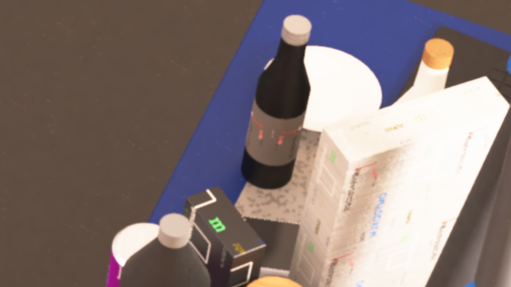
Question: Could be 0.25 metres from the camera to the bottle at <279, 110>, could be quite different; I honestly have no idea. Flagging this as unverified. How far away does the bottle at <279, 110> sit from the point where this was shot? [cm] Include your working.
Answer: Actual size ≈ 6.0 cm
Edges: (254, 96), (307, 108)
Size in the image = √((307 - 254)² + (108 - 96)²) = 54 px
Focal length ≈ 2500 px
Depth = focal length × actual size / size in the image = 2500 × 6.0 / 54 = 277.8 cm
